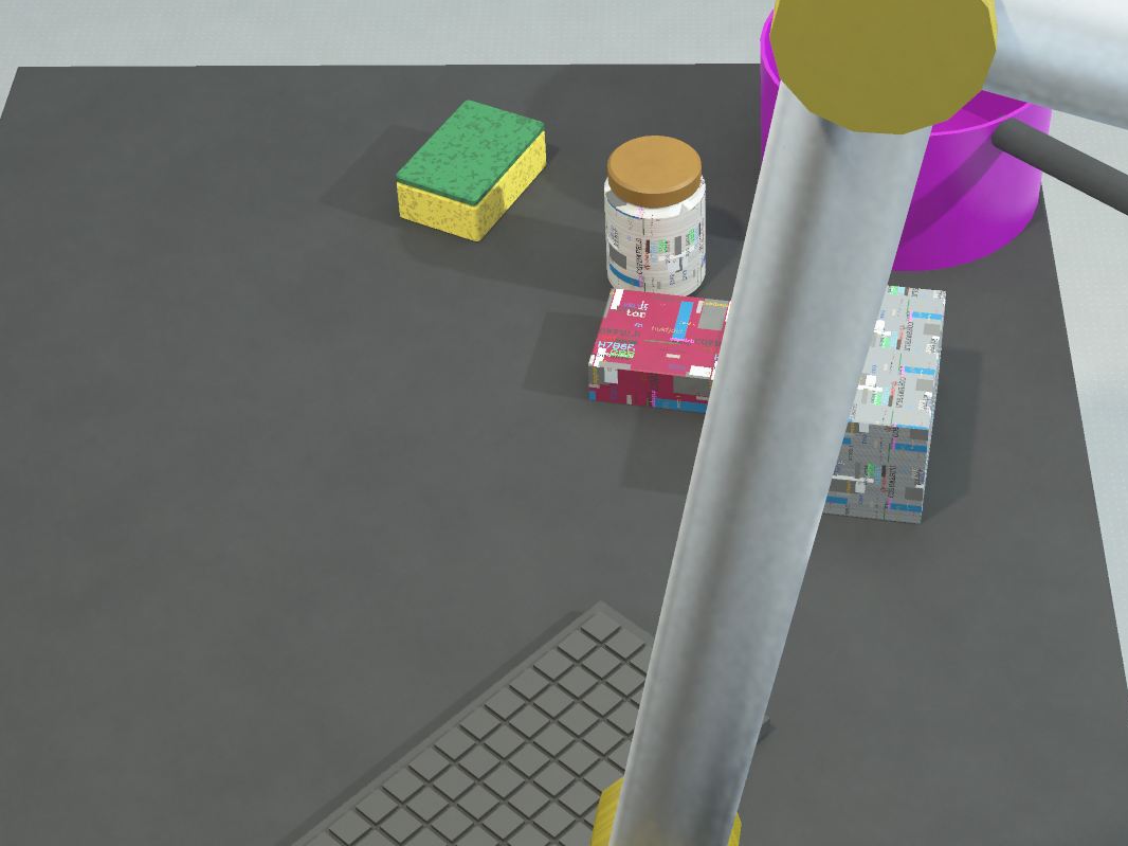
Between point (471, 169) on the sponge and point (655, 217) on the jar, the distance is 0.5 feet.
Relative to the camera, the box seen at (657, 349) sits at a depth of 5 feet.
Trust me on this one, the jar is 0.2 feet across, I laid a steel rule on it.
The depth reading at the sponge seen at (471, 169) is 5.1 feet.
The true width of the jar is 0.2 feet.
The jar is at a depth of 4.8 feet.
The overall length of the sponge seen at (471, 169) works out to 0.3 feet.
